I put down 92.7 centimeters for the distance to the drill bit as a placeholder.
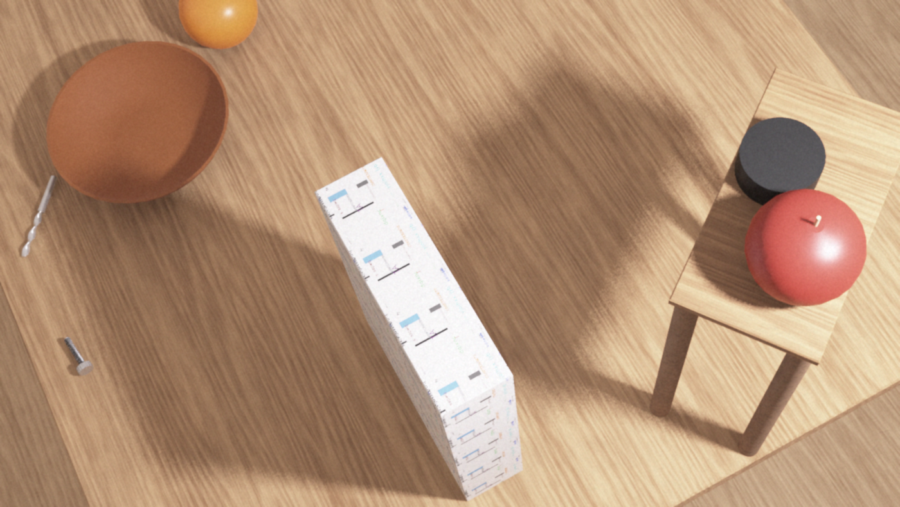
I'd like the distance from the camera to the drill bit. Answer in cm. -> 118.5
